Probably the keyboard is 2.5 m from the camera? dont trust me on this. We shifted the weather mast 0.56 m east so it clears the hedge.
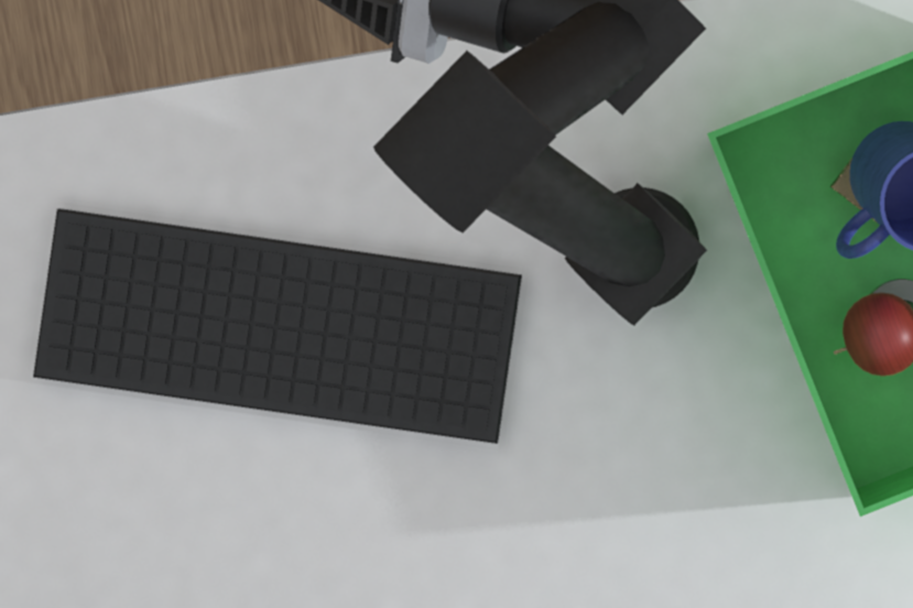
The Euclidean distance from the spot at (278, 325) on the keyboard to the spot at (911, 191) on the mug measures 0.49 m.
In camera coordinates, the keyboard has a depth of 2.27 m.
